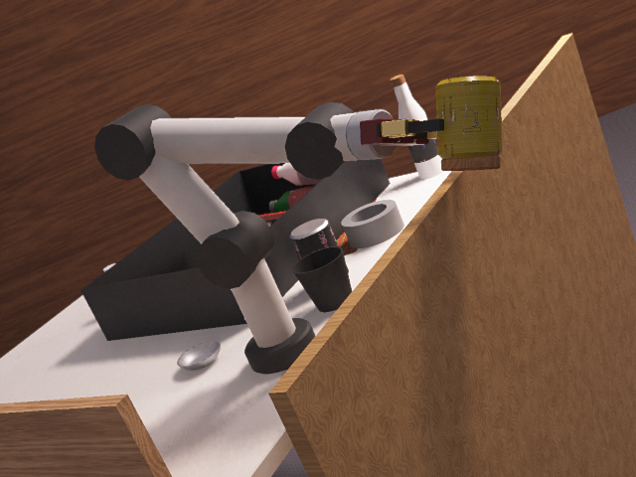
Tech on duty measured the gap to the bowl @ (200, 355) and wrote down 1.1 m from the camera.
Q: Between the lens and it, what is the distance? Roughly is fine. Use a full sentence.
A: Measured from the camera, the bowl @ (200, 355) is 1.1 m away.
